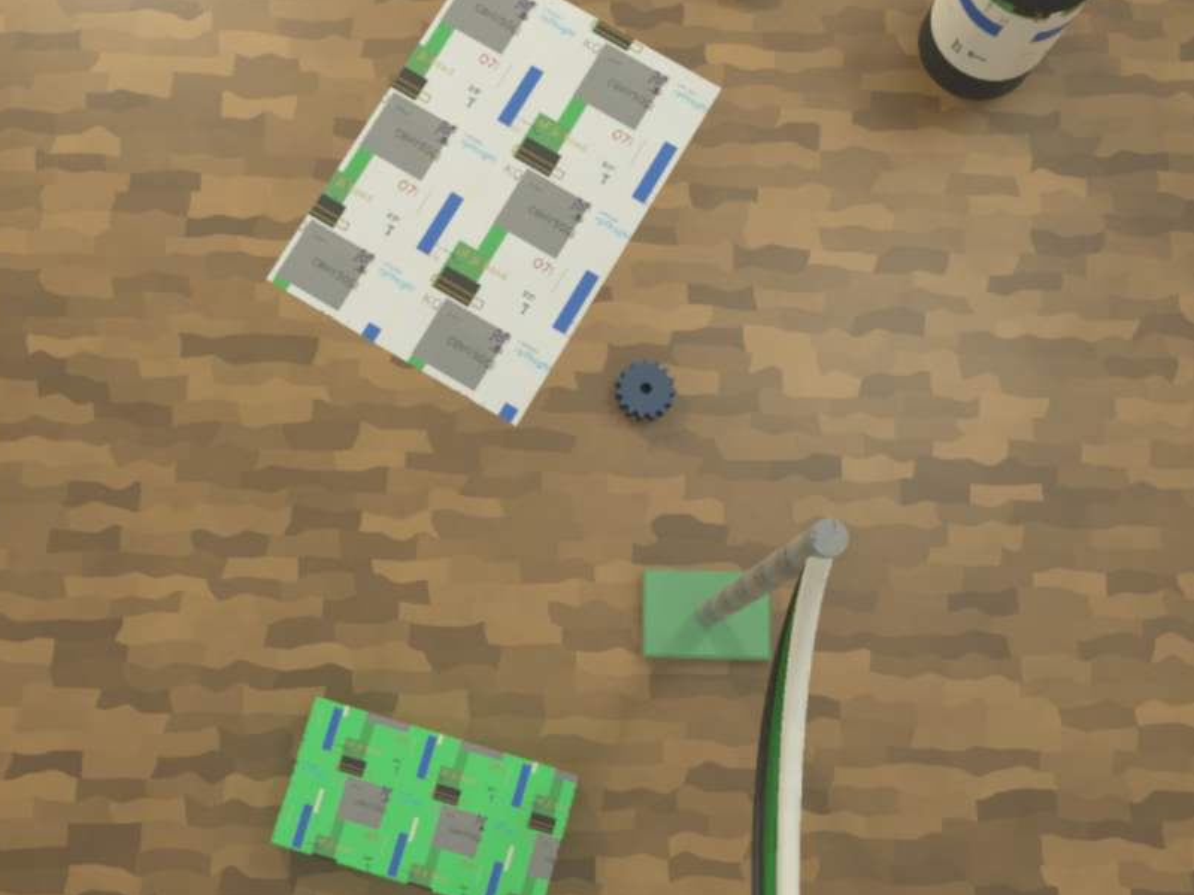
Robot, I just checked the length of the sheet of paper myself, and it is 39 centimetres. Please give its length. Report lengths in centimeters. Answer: 39 cm.
